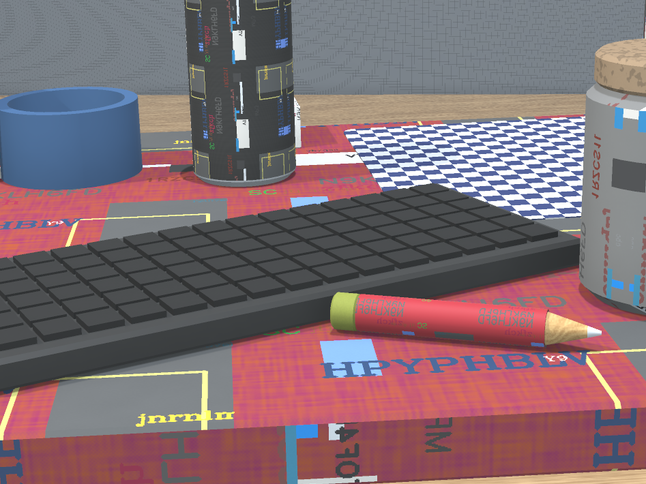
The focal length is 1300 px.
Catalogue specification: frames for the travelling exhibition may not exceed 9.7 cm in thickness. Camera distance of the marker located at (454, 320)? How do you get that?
Actual span ~ 11.5 cm
Opposite edges: (330, 309), (601, 333)
Apparent span = sqrt((601 - 330)**2 + (333 - 309)**2) = 272 px
Distance from the camera = focal length * actual span / apparent span = 1300 * 11.5 / 272 = 55.0 cm
